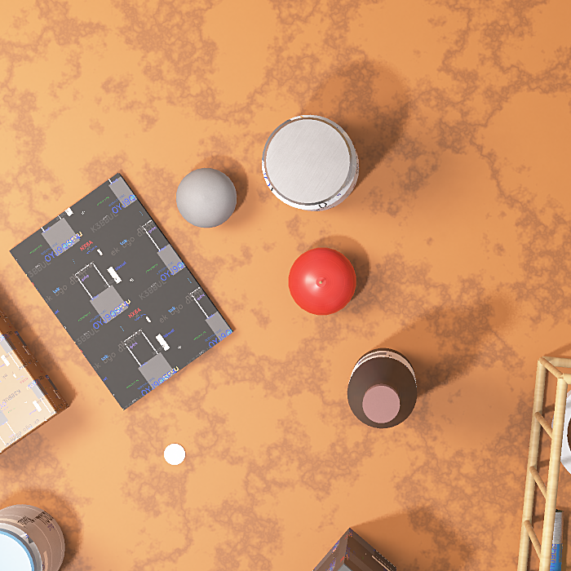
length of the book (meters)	0.18
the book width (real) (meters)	0.13
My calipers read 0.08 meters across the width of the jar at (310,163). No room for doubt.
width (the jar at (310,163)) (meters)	0.08
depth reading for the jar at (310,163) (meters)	1.39
